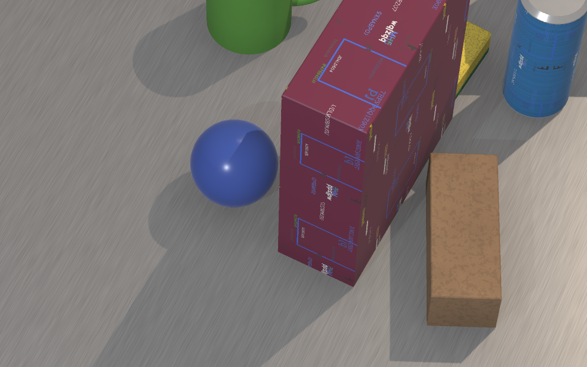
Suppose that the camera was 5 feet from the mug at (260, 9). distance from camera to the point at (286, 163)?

That's 5 feet.

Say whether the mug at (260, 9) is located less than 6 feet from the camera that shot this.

Yes

